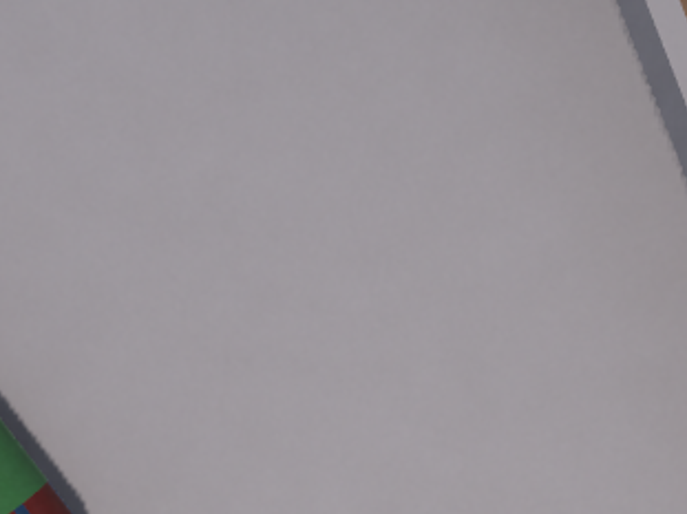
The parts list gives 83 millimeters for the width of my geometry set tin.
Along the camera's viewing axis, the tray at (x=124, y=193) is 210 millimeters out.
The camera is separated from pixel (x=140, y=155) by 210 millimeters.
